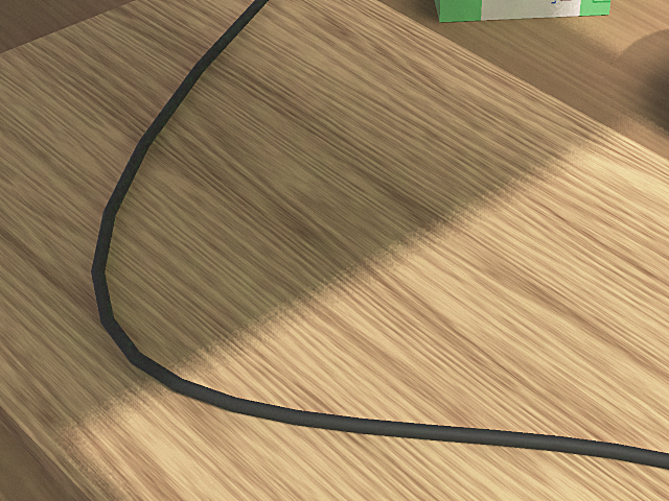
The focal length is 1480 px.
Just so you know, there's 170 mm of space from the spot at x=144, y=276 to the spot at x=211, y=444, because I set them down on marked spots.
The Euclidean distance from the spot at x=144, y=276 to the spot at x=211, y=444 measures 170 mm.
